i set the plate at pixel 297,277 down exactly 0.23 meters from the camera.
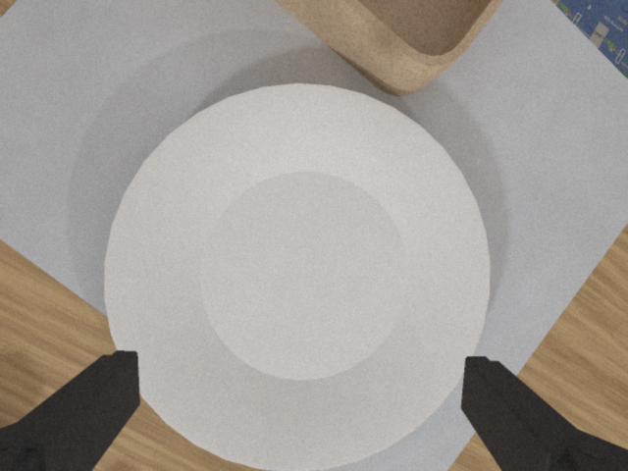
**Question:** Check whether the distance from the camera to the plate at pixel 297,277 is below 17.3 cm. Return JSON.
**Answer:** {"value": false}

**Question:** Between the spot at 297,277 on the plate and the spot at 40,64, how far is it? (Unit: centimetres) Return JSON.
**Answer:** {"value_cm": 18.4}

